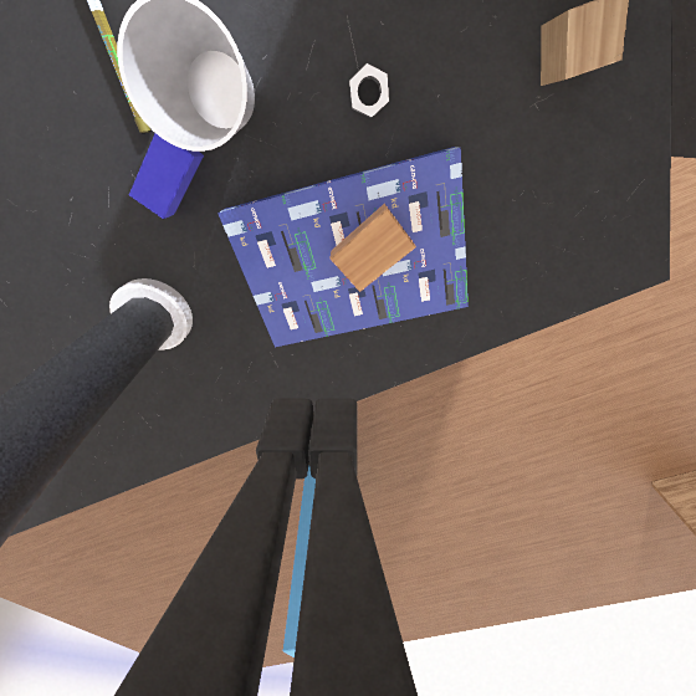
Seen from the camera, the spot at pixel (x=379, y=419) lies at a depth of 71.6 inches.
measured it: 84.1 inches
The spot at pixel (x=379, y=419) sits 84.1 inches from the camera.
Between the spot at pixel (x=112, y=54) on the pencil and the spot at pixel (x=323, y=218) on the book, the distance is 10 inches.
